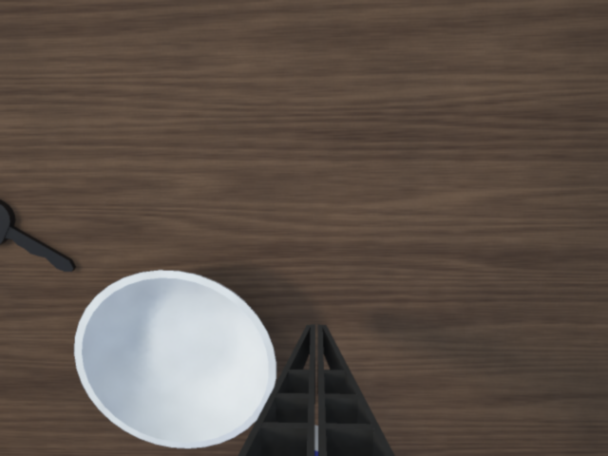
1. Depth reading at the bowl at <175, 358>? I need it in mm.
The camera is 173 millimetres from the bowl at <175, 358>.
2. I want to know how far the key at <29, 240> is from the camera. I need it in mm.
The key at <29, 240> sits about 162 millimetres away.
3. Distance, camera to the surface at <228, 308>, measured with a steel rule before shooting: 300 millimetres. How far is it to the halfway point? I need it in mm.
Going by the figure you gave, it's 150 millimetres.
